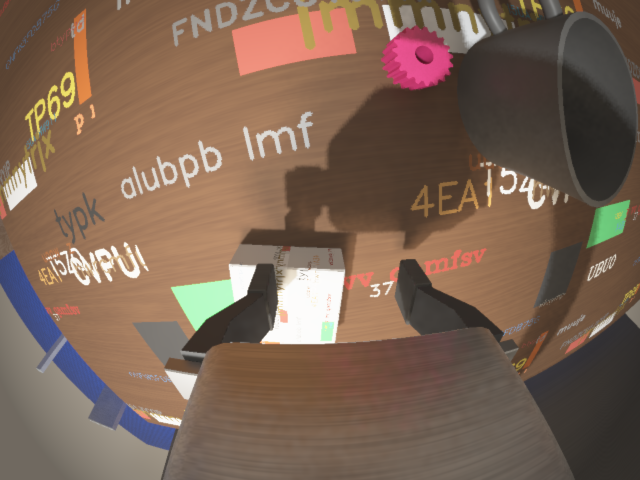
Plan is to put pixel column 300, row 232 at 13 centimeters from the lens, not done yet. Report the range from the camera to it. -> 15.2 centimeters
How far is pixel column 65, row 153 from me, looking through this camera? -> 11.7 centimeters
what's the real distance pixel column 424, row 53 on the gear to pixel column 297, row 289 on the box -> 14.3 centimeters
